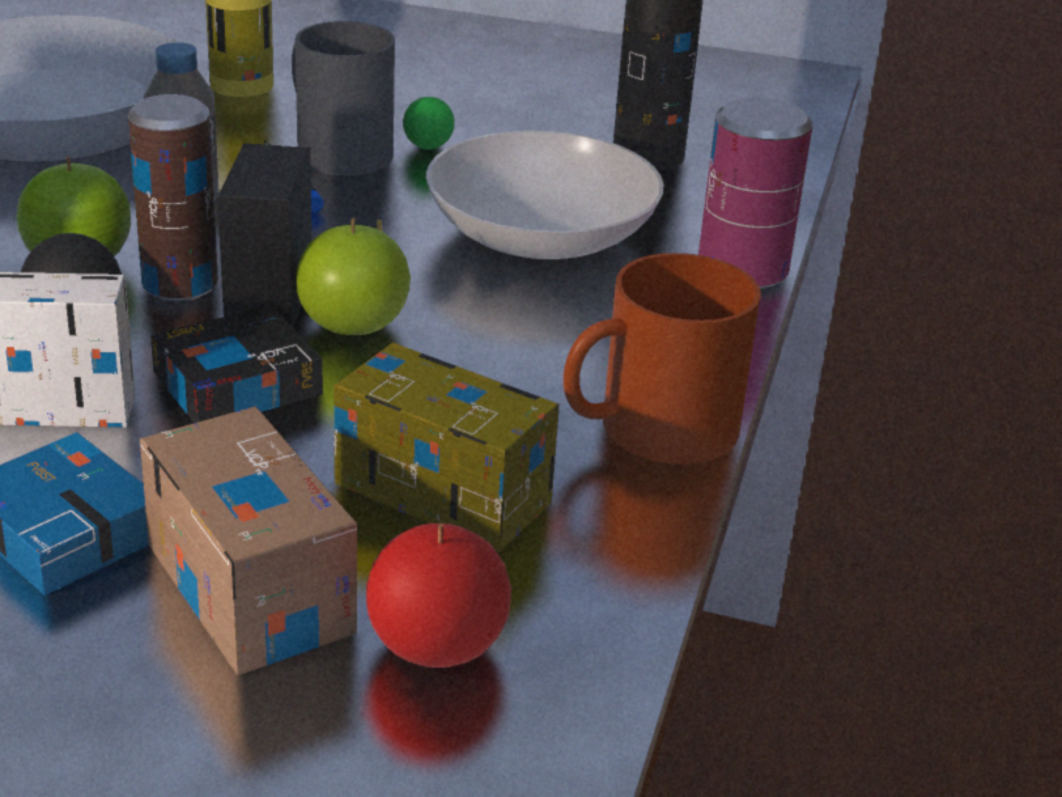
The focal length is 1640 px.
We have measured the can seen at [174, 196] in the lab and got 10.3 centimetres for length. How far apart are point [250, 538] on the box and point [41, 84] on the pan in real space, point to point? The Euclidean distance from point [250, 538] on the box to point [41, 84] on the pan measures 56.9 centimetres.
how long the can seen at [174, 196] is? The span of the can seen at [174, 196] along its longest direction is 10.3 centimetres.
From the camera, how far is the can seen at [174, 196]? The camera sees the can seen at [174, 196] at a depth of 79.7 centimetres.
